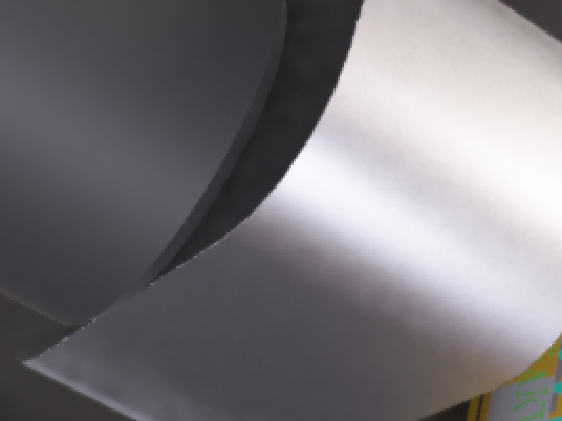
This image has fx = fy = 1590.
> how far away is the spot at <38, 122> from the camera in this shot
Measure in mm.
220 mm
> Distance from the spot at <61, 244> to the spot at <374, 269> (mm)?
45 mm
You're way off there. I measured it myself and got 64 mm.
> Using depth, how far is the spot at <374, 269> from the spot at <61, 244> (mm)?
64 mm
